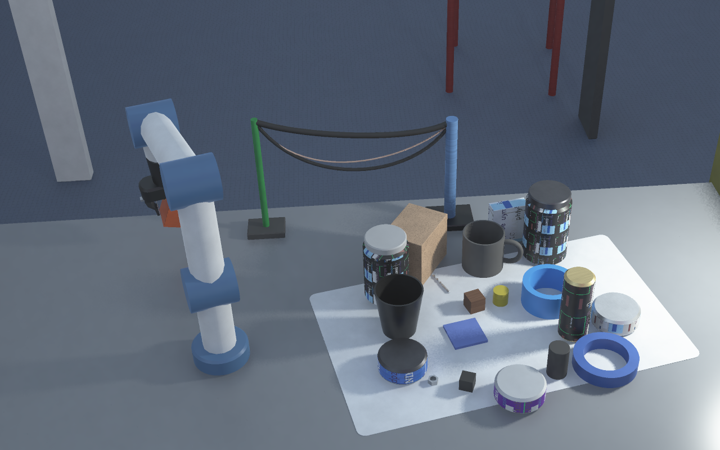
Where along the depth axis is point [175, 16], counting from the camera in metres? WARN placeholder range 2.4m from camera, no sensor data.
4.3m.
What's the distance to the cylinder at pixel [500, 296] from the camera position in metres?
1.8m.
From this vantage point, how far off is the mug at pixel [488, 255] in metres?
1.8m.
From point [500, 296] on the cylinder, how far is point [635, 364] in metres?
0.3m.
